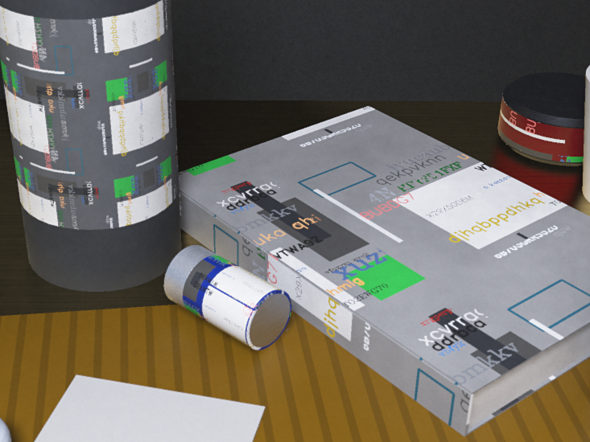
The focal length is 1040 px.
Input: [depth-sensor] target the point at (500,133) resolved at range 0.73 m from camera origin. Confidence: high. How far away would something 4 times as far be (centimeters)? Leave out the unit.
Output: 292
